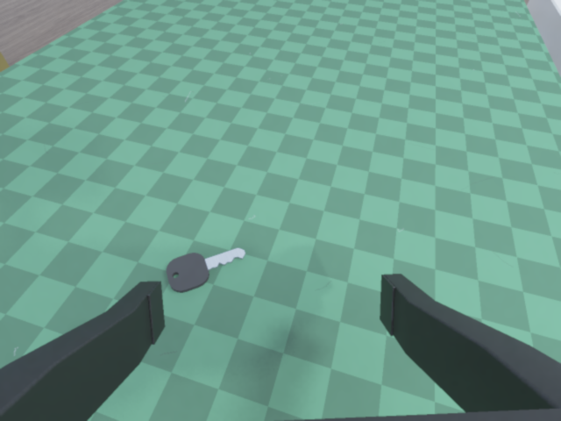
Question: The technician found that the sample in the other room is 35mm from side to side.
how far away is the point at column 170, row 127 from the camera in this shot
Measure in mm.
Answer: Approx. 305mm.

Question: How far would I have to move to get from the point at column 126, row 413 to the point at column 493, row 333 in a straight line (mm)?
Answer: Approx. 162mm.

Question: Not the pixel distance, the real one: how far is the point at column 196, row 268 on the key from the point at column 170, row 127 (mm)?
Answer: Approx. 155mm.

